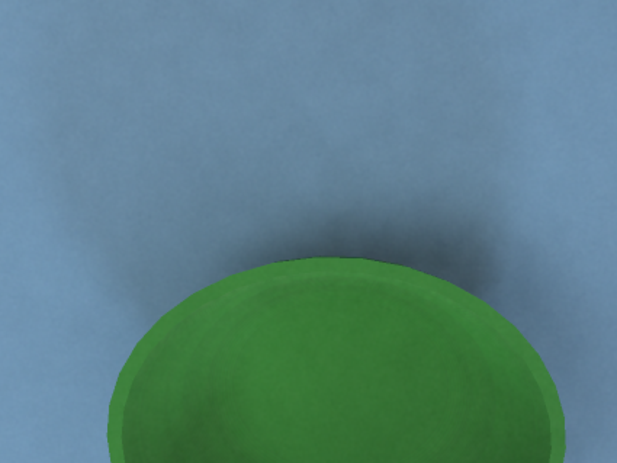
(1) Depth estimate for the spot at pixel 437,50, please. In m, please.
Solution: About 0.158 m from the camera.
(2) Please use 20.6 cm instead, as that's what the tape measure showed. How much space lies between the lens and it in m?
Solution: Using the given value, 0.206 m.
